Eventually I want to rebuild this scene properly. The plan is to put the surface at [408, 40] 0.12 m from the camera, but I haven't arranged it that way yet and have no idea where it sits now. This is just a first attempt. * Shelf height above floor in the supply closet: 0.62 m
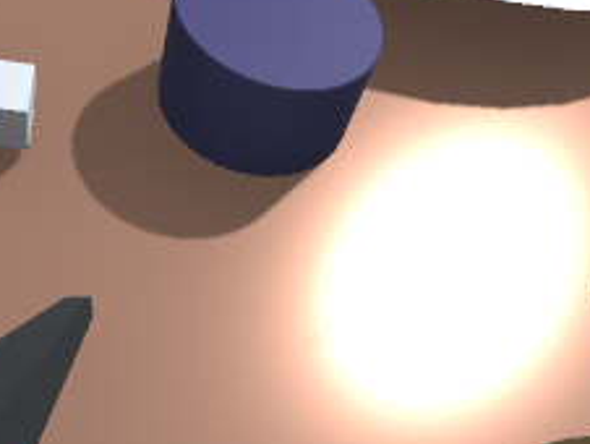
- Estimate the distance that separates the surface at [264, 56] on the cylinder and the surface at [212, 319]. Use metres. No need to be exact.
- About 0.05 m.
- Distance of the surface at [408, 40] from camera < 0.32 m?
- Yes.
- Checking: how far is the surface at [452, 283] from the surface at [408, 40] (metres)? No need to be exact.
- It's about 0.08 m.
